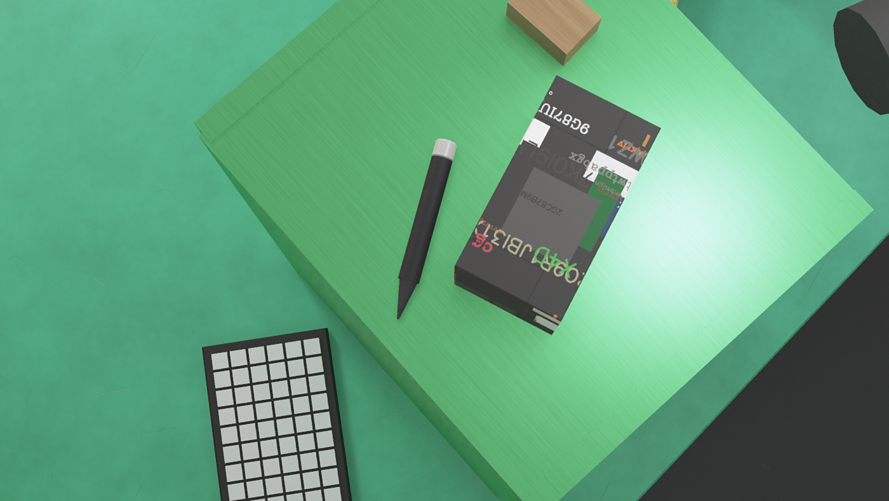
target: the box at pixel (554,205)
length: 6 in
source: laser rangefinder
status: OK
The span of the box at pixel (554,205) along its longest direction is 6 in.
